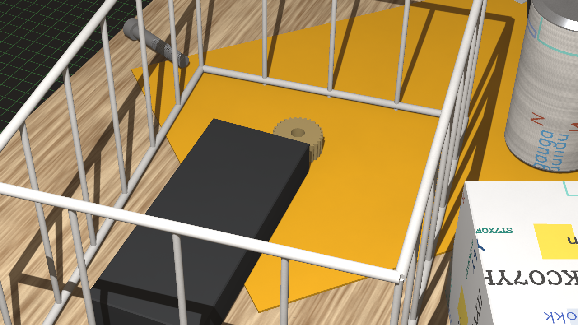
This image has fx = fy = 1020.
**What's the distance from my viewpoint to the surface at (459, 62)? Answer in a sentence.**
The surface at (459, 62) is at a depth of 54.3 cm.

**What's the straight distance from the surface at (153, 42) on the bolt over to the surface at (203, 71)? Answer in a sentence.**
The distance from the surface at (153, 42) on the bolt to the surface at (203, 71) is 4.9 cm.

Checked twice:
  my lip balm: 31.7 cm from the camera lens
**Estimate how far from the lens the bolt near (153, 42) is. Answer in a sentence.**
The distance between the lens and the bolt near (153, 42) is 79 cm.

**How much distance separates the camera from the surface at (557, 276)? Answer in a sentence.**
The depth of the surface at (557, 276) is 50.6 cm.

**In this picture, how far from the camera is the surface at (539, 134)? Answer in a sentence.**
Seen from the camera, the surface at (539, 134) lies at a depth of 68 cm.

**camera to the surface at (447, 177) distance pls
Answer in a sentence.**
The depth of the surface at (447, 177) is 64.6 cm.

